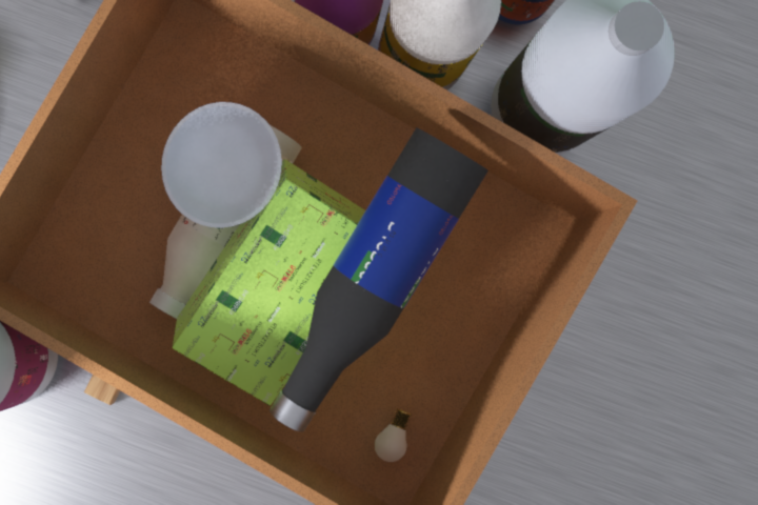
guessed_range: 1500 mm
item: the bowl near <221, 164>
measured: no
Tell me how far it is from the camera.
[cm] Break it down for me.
True size: about 9.2 cm
Edge pixels: (162, 164), (280, 164)
Apparent size = 280 - 162 = 118 px
Focal length: about 1260 px
Distance = focal length * true size / apparent size = 1260 * 9.2 / 118 = 98.2 cm
